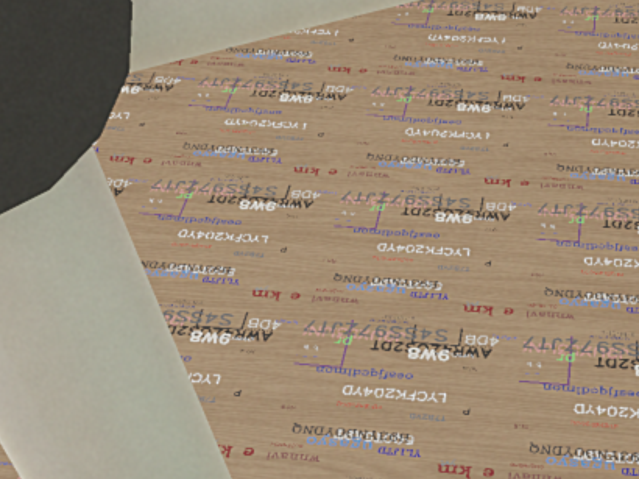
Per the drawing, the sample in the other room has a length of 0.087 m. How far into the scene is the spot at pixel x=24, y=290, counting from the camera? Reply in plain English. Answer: Close to 0.454 m.
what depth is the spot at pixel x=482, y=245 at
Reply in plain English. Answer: The spot at pixel x=482, y=245 sits about 2.469 m away.
